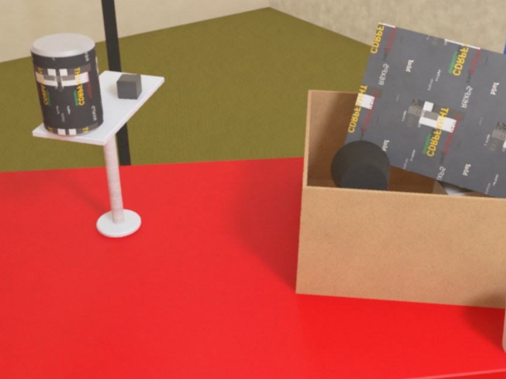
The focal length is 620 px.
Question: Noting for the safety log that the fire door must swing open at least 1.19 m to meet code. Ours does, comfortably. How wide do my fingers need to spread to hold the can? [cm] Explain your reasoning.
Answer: Depth ≈ 74.8 cm
Opposite edges: (37, 90), (99, 79)
Size in the image = √((99 - 37)² + (90 - 79)²) = 63 px
Actual size = depth × size in the image / focal length = 74.8 × 63 / 620 = 7.6 cm
